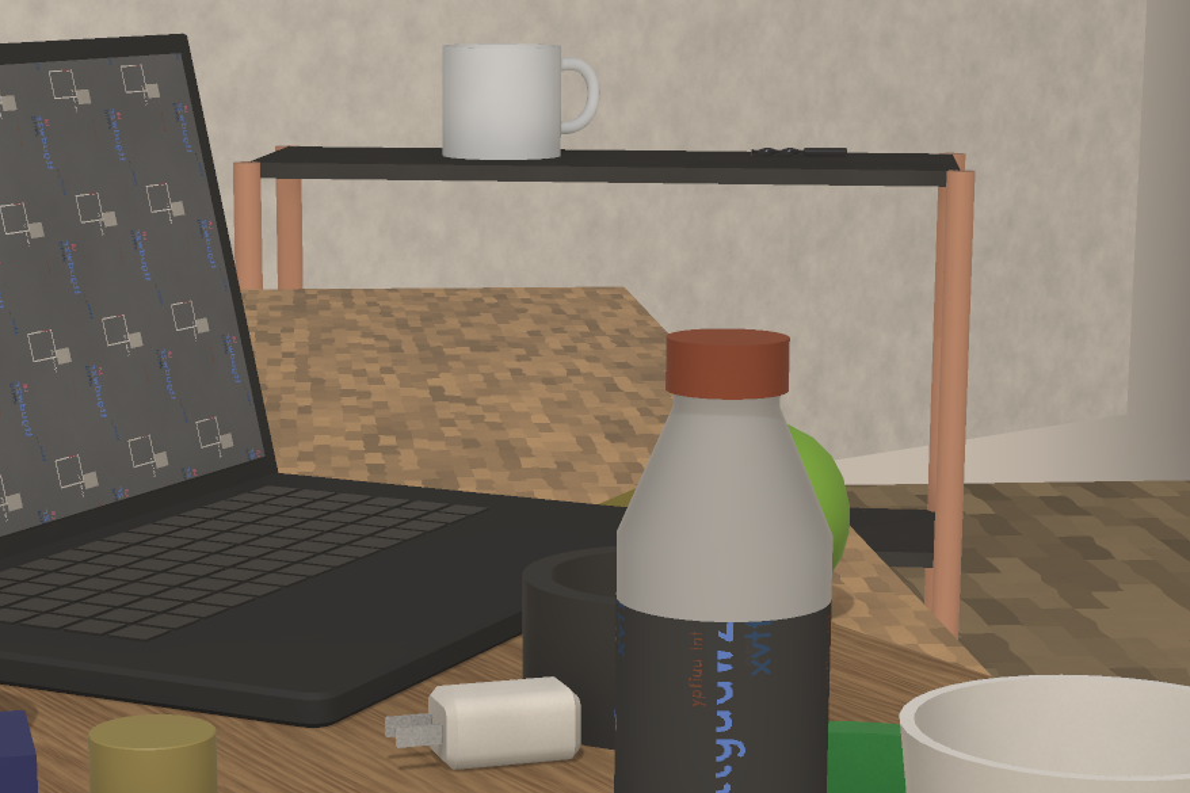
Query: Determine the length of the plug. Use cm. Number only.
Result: 6.2
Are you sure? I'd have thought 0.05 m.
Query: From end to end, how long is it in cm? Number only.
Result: 6.2
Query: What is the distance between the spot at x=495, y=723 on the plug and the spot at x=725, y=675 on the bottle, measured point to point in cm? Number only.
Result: 21.5
